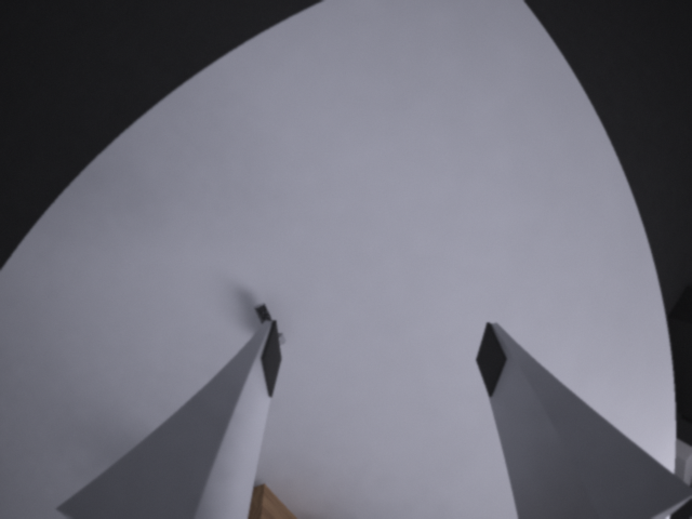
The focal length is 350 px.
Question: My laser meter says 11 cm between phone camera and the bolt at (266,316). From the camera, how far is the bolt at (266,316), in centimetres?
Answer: 11 cm

